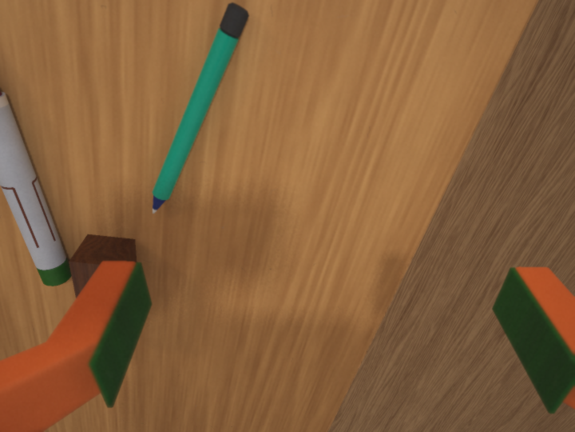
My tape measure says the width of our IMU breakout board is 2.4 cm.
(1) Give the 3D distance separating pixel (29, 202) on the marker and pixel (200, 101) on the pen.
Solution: 9.3 cm
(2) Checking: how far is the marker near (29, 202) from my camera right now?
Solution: 17.9 cm
